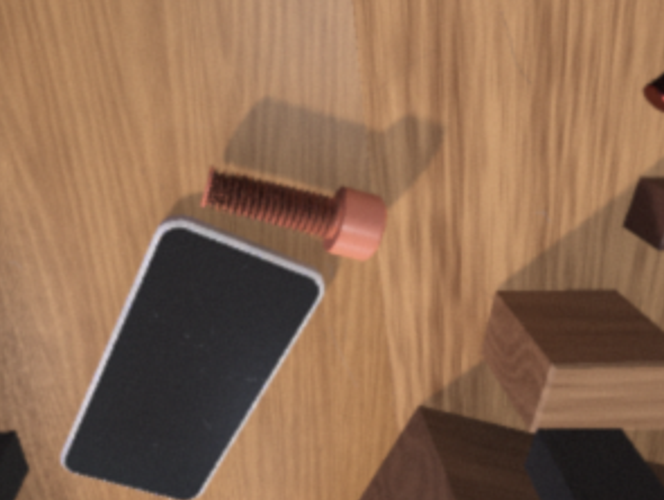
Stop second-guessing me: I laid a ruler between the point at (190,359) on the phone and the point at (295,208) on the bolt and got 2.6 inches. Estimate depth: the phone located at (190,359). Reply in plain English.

In camera coordinates, the phone located at (190,359) has a depth of 6.5 inches.

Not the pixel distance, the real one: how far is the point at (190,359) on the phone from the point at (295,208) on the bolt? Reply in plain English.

The 3D distance between the point at (190,359) on the phone and the point at (295,208) on the bolt comes to 2.6 inches.

